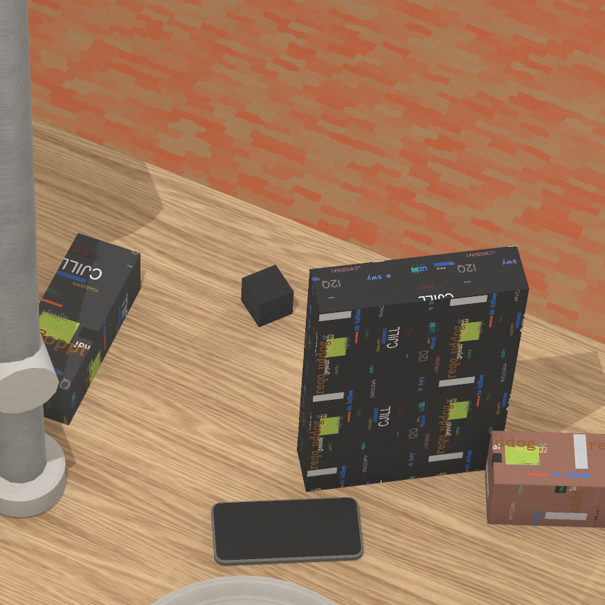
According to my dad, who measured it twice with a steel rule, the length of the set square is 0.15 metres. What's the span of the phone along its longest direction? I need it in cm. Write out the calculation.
Depth ≈ 259.0 cm
Edge pixels: (212, 534), (360, 528)
Span in the image = √((360 - 212)² + (534 - 528)²) = 148 px
Focal length ≈ 2740 px
Actual span = depth · span in the image / focal length = 259.0 · 148 / 2740 = 14.0 cm
